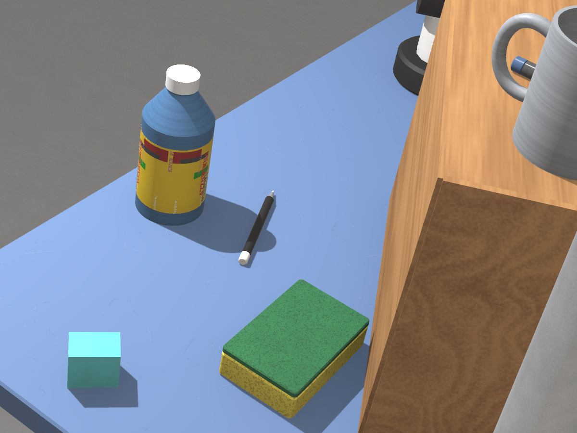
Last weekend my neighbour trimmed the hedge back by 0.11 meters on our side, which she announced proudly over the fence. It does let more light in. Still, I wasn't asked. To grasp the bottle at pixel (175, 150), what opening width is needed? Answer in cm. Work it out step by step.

Depth: about 92.5 cm
Opposite edges: (140, 141), (211, 148)
Apparent size = sqrt((211 - 140)^2 + (148 - 141)^2) = 71 px
Focal length: about 1010 px
Real size = depth * apparent size / focal length = 92.5 * 71 / 1010 = 6.5 cm
